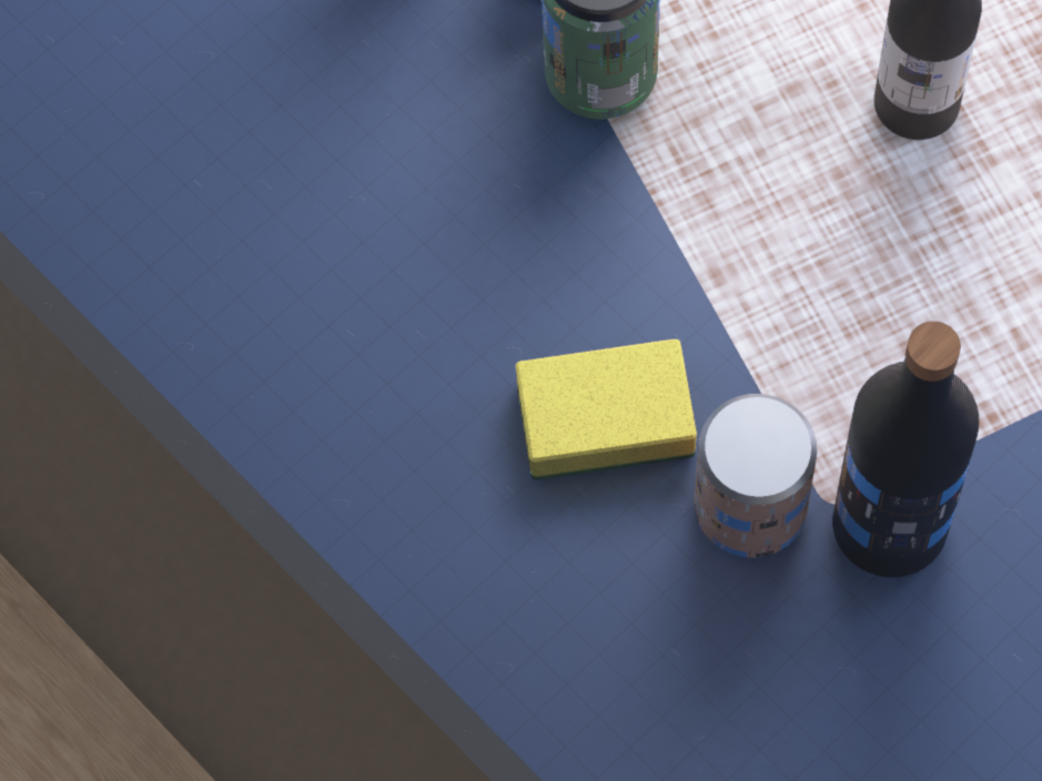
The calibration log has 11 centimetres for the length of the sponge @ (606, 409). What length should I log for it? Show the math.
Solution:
Physical size = 11.0 cm, as given
No estimate is needed, so the answer is 11.0 cm.
